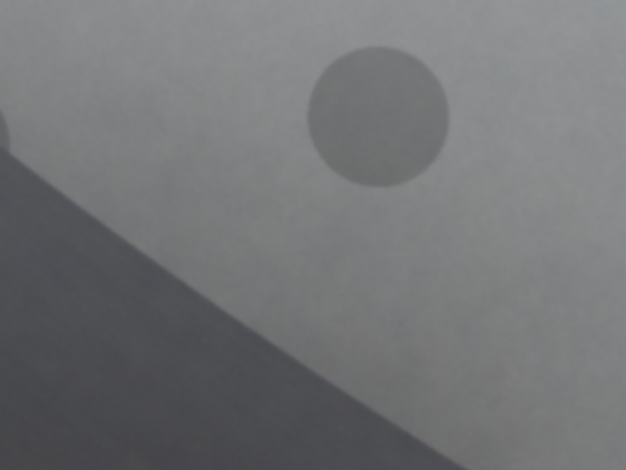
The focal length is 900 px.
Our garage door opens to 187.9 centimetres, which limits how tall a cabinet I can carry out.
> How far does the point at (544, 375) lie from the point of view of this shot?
8.3 centimetres
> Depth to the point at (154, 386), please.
6.8 centimetres
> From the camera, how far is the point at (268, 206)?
8.3 centimetres
